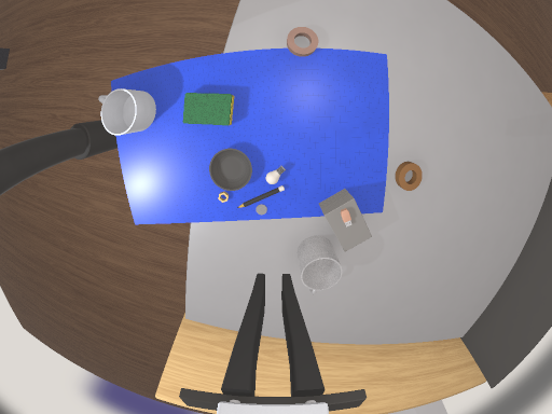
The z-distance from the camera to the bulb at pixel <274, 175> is 44.6 cm.
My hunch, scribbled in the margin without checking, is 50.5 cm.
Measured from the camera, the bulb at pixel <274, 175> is 44.6 cm away.
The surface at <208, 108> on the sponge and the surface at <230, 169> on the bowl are 12.9 cm apart.
